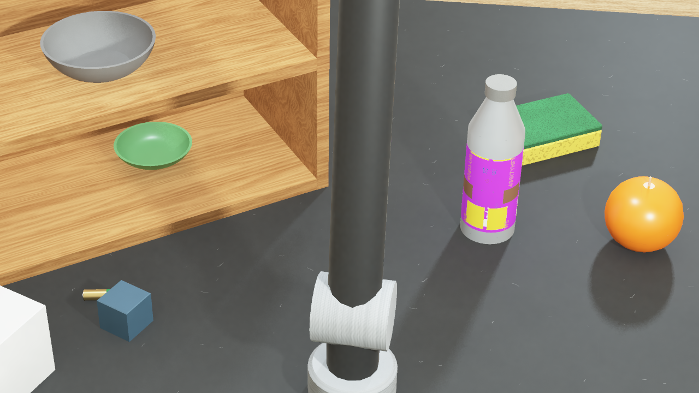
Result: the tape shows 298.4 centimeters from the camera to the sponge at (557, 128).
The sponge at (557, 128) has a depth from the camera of 298.4 centimeters.
